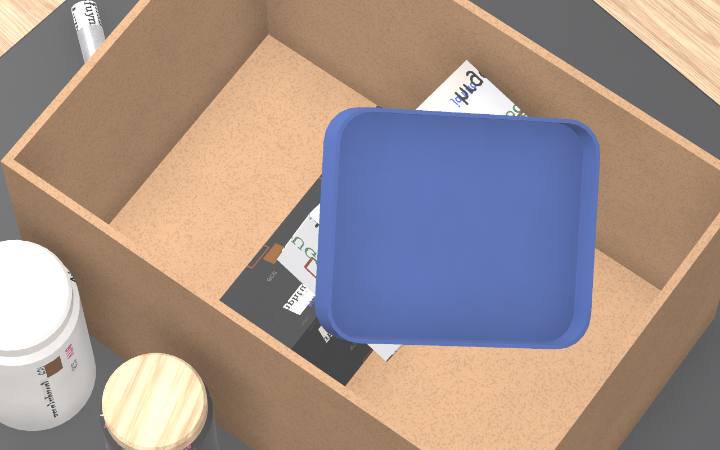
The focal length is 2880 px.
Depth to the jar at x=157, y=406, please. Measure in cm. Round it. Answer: 179 centimetres
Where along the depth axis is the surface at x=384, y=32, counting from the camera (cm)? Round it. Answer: 191 centimetres
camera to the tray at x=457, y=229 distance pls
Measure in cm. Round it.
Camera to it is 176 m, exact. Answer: I think there's been a mix-up: it looks like 176 centimetres, not 176 m.
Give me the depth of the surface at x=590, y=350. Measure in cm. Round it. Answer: 195 centimetres
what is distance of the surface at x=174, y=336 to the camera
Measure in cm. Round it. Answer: 183 centimetres
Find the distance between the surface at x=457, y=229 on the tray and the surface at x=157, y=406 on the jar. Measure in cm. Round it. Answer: 22 centimetres
